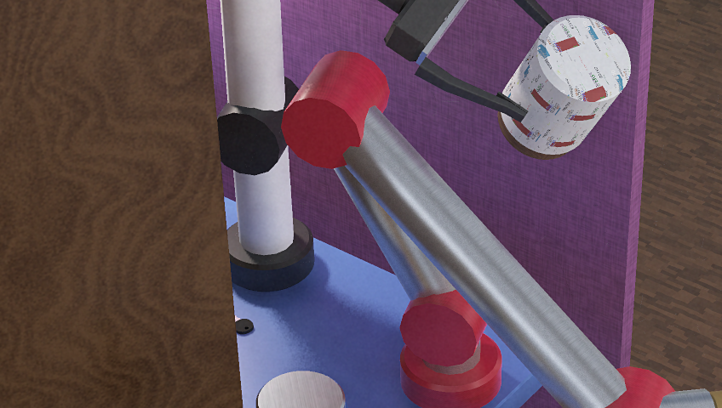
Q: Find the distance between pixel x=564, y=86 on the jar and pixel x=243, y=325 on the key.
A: 0.43 metres.
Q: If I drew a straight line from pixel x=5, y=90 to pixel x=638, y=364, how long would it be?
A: 1.82 metres.
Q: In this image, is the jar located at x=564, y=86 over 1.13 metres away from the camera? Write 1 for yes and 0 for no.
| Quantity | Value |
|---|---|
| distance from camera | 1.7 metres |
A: 1.
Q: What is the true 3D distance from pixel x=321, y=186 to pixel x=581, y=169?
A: 0.37 metres.
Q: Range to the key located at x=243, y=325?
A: 1.93 metres.
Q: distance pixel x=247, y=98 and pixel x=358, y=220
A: 0.34 metres.
